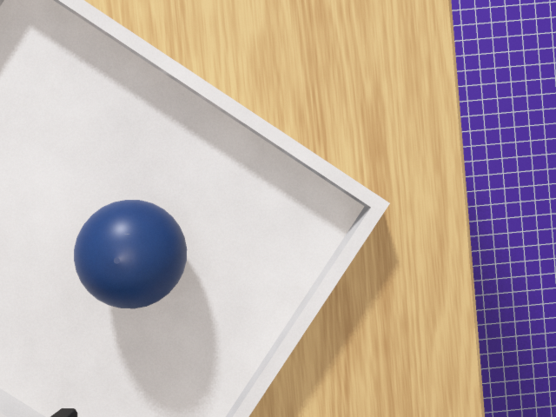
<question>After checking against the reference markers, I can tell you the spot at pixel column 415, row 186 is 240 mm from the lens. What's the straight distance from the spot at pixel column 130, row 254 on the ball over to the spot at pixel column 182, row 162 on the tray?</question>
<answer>57 mm</answer>
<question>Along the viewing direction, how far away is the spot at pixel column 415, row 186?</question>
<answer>240 mm</answer>
